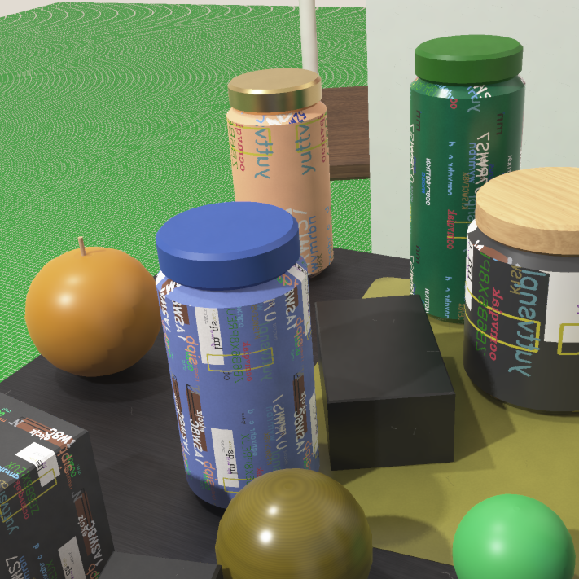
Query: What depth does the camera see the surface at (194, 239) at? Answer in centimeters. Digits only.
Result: 32.8
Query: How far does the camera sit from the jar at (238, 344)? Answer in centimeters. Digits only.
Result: 32.7
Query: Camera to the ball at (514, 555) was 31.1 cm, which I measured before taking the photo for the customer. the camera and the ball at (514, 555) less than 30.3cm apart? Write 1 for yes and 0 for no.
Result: 0
